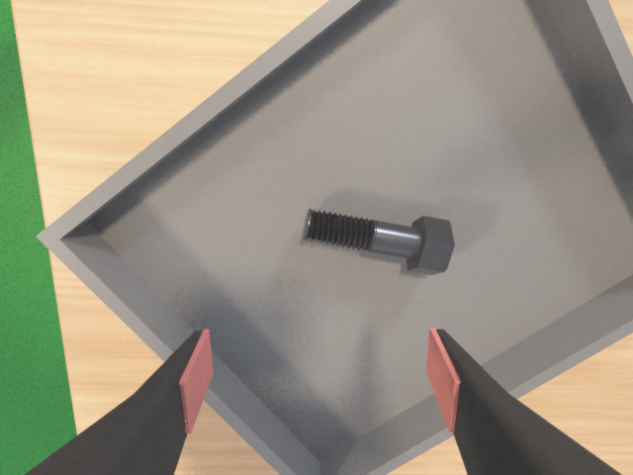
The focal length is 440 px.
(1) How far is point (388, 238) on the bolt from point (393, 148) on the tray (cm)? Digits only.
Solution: 4.3
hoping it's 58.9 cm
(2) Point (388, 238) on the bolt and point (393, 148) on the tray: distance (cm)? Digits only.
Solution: 4.3
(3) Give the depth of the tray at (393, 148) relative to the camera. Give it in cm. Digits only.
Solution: 20.9
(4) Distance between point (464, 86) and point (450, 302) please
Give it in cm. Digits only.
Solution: 11
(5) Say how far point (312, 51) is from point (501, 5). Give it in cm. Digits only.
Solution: 8.4
